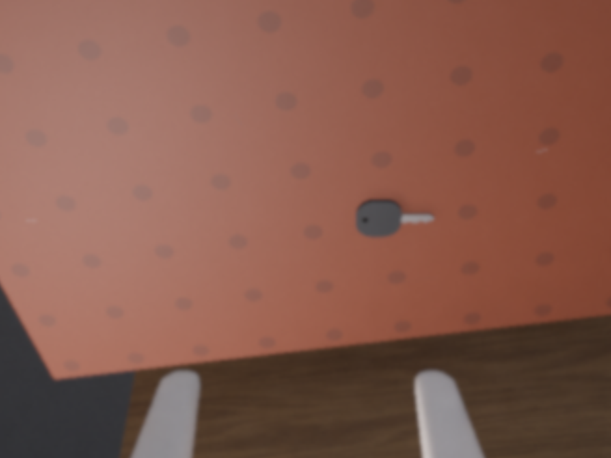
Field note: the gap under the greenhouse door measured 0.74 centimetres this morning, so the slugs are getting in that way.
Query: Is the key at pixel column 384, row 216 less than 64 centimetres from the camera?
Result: Yep
